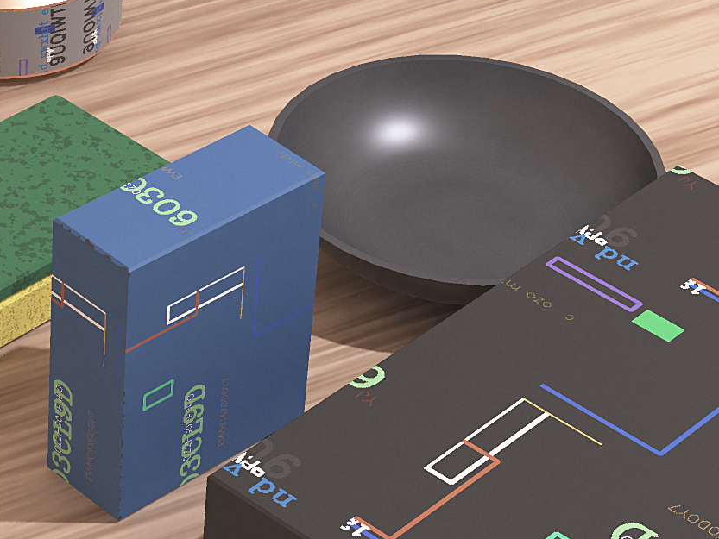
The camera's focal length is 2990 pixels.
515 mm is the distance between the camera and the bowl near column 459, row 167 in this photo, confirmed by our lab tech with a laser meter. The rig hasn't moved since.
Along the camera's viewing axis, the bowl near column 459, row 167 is 515 mm out.
